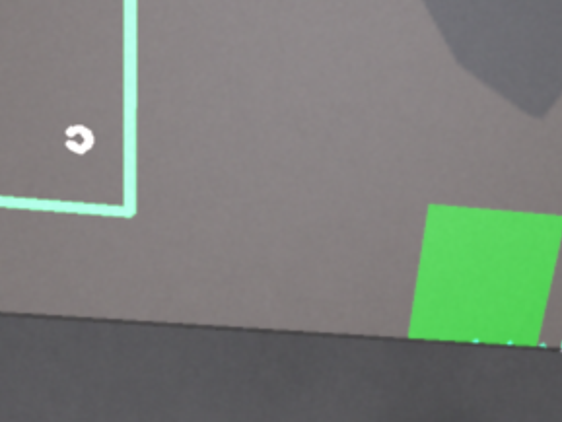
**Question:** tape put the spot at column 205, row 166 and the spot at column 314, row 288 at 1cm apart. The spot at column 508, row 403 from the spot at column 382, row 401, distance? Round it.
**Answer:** 2cm

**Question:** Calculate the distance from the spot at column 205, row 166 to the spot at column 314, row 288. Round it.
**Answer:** 1cm

